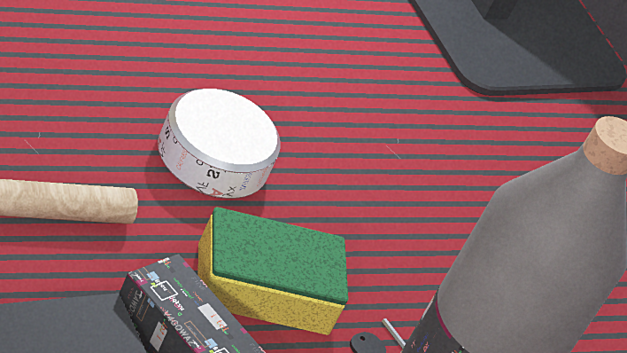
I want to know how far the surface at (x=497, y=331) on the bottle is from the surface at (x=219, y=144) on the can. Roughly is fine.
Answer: 33 cm
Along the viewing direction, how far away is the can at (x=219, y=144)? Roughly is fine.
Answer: 144 cm
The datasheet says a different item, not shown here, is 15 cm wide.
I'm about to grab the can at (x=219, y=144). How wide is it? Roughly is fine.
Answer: 8 cm
